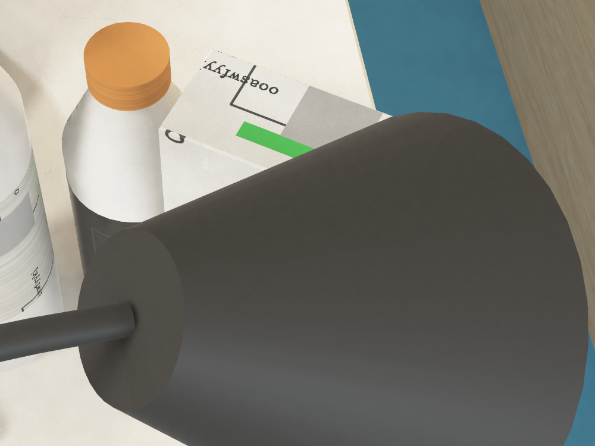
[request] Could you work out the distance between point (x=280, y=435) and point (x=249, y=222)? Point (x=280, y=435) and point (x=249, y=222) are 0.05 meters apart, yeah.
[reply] 0.05 meters
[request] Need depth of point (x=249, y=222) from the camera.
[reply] 0.32 meters
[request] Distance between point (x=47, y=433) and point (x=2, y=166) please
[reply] 0.15 meters
